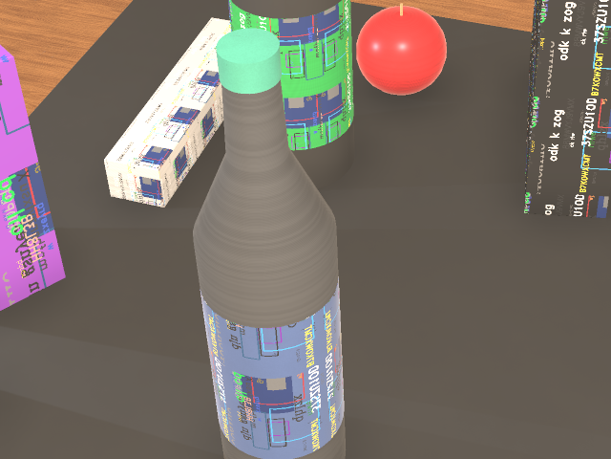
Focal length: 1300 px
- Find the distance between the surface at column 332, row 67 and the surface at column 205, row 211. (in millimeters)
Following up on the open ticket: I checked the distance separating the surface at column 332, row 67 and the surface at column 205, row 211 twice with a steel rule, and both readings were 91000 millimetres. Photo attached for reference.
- That 91000 millimetres doesn't fit this picture. I'd estimate 296 millimetres.
